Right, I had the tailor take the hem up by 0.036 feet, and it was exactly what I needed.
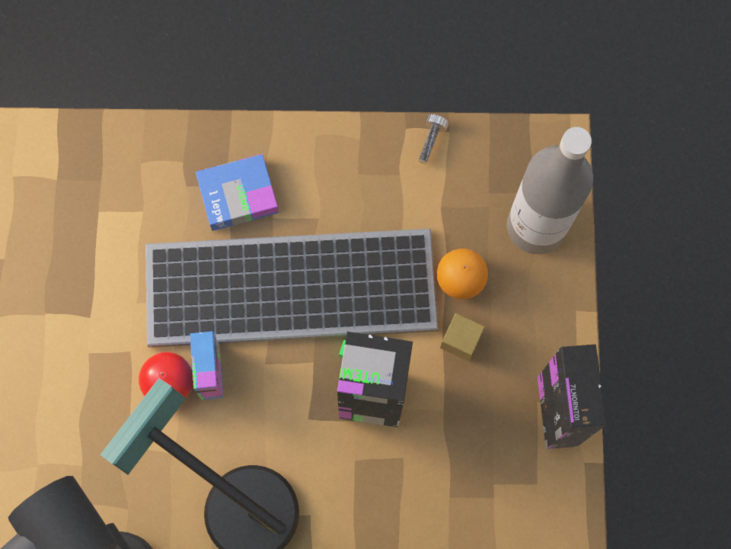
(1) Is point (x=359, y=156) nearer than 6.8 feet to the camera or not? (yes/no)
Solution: Yes
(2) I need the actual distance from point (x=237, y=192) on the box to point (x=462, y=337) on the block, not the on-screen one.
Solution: 1.1 feet
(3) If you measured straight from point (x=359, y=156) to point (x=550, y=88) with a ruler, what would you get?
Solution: 3 feet
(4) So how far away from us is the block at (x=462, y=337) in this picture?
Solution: 5.1 feet
